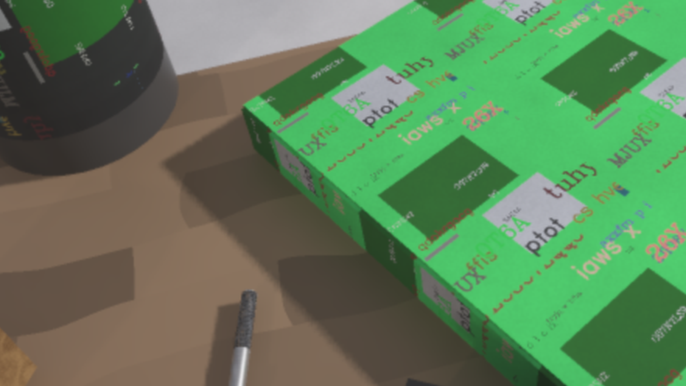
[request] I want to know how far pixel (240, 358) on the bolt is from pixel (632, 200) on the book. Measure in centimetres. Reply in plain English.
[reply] The segment joining pixel (240, 358) on the bolt and pixel (632, 200) on the book has a length of 9.8 centimeters.
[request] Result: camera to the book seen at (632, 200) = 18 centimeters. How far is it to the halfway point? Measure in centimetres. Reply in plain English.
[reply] That would be 9 centimeters.
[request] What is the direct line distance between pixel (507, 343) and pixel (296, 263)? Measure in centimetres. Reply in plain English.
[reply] Straight-line distance, pixel (507, 343) to pixel (296, 263): 6.5 centimeters.
